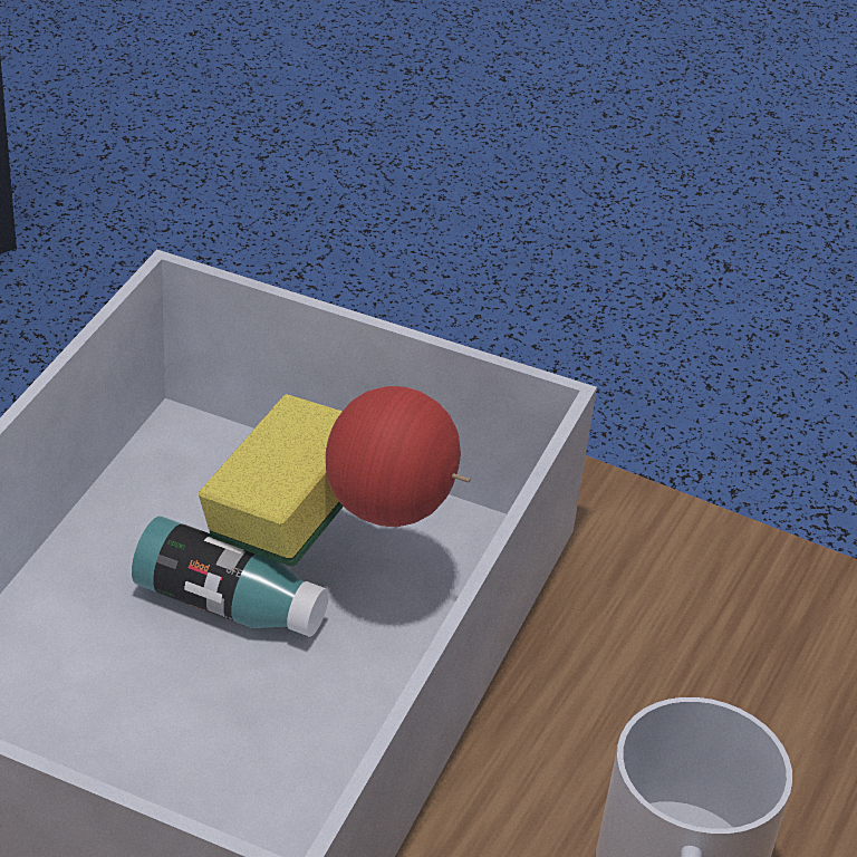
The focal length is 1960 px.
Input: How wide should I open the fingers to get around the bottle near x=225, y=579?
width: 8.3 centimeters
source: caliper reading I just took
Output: 8.3 centimeters.
